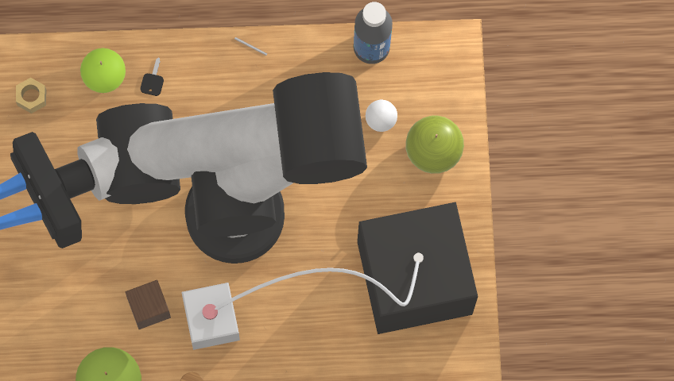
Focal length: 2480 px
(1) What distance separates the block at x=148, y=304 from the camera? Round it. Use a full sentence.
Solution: The range from the camera to the block at x=148, y=304 is 3.2 m.
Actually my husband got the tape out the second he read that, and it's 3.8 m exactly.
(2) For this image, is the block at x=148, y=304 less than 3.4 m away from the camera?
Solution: no
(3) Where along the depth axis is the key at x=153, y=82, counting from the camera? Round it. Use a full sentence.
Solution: The scene depth at the key at x=153, y=82 is 3.9 m.
